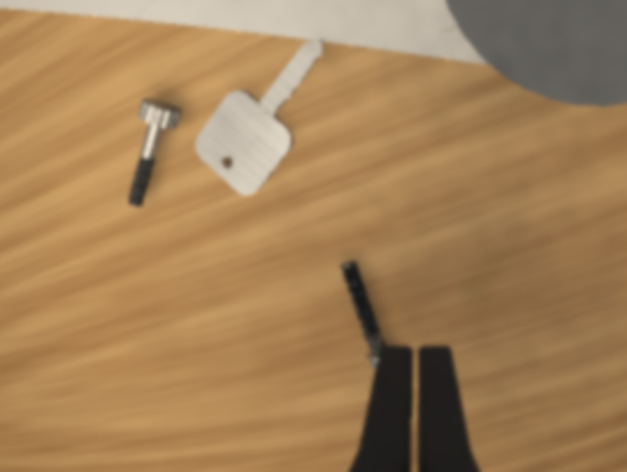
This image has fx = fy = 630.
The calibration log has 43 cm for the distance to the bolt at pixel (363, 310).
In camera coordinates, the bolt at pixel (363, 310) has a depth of 43 cm.
